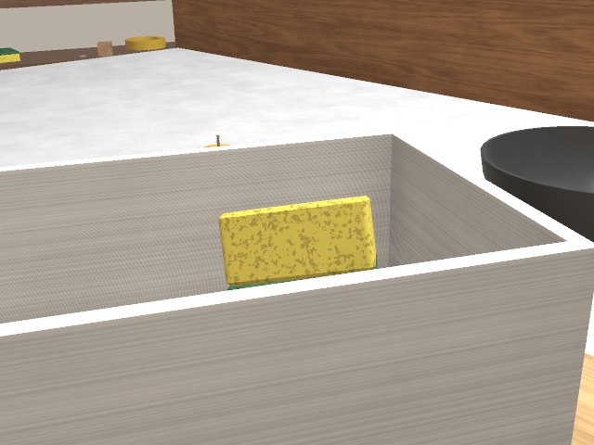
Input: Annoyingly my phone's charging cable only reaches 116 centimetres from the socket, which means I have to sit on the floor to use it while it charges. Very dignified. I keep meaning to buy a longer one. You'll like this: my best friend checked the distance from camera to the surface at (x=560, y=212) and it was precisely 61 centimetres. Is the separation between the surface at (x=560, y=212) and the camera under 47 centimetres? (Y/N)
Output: N
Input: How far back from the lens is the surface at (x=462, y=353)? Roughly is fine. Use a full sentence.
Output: Relative to the camera, the surface at (x=462, y=353) sits at a depth of 34 centimetres.
